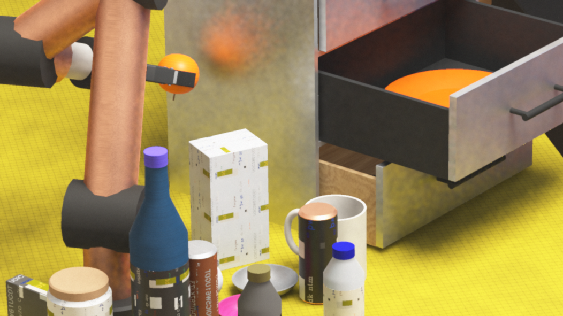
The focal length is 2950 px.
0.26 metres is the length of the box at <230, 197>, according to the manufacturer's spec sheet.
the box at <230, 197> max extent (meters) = 0.26
